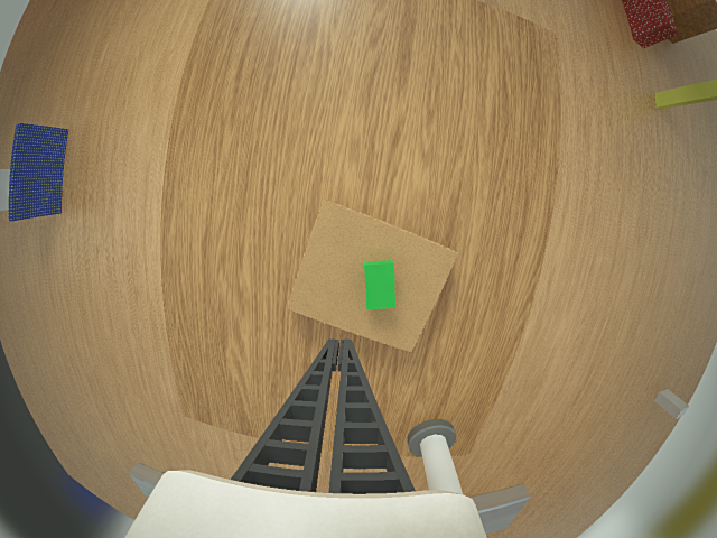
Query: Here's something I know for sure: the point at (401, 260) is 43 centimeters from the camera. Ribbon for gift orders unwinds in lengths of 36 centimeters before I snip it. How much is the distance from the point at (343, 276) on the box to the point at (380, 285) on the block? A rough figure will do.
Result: 6 centimeters
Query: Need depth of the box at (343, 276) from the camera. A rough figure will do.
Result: 44 centimeters
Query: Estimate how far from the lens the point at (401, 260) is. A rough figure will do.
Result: 43 centimeters
